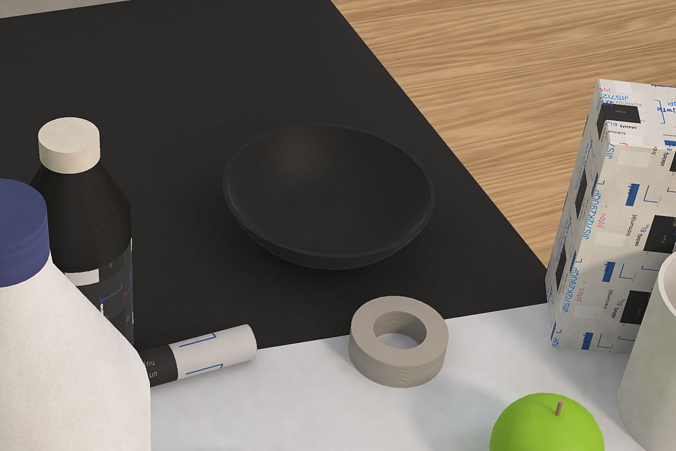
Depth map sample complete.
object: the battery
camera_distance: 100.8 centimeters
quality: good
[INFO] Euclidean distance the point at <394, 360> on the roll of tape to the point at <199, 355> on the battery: 15.6 centimeters
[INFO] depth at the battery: 100.8 centimeters
